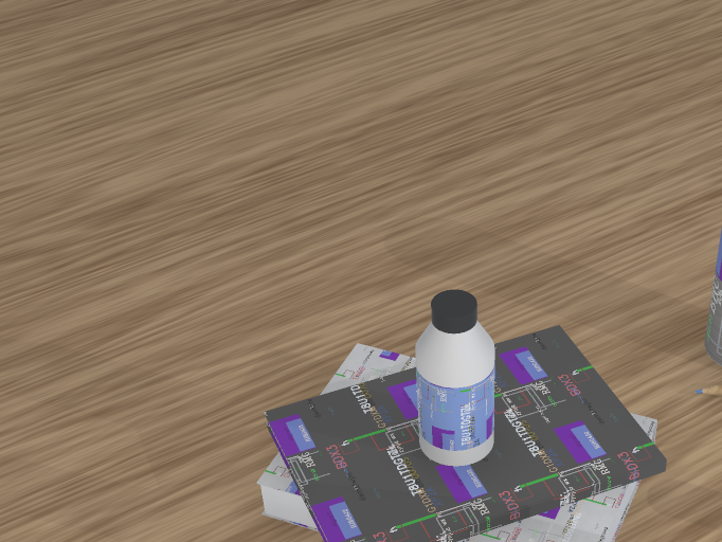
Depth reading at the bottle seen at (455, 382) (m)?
0.873 m.
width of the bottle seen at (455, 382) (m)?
0.051 m.
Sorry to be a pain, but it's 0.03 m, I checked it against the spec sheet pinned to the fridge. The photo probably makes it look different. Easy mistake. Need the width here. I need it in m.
0.03 m.
